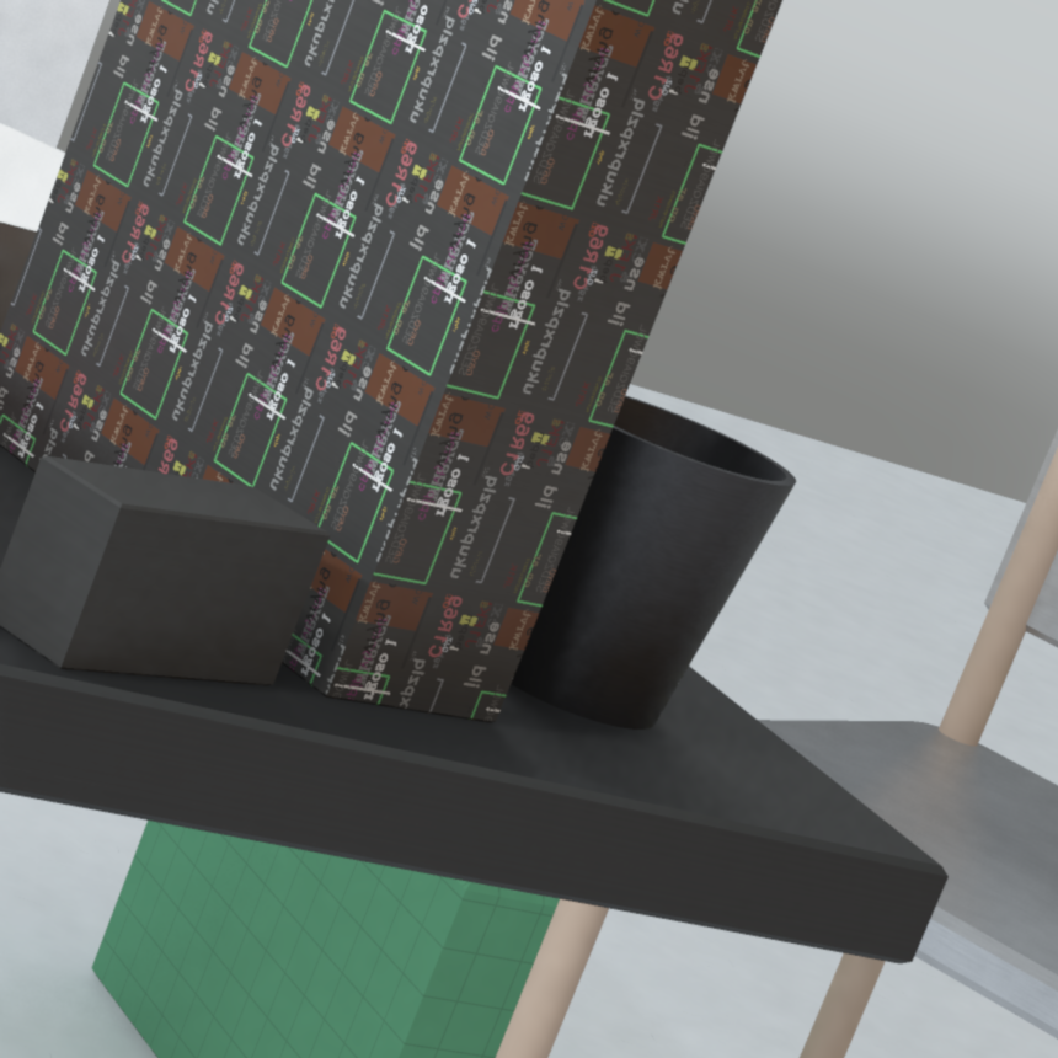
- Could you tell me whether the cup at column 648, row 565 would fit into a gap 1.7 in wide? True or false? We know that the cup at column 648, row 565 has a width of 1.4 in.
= true
